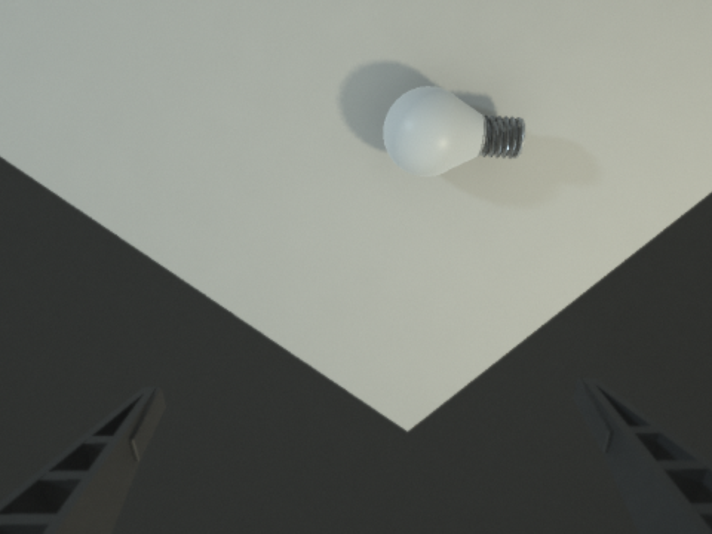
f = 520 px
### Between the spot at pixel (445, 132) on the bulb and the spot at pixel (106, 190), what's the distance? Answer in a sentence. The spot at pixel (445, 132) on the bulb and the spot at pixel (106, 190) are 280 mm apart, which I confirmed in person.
Measured in 3D, the distance from the spot at pixel (445, 132) on the bulb to the spot at pixel (106, 190) is 280 mm.

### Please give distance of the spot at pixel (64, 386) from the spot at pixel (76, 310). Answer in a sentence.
Measured in 3D, the distance from the spot at pixel (64, 386) to the spot at pixel (76, 310) is 300 mm.

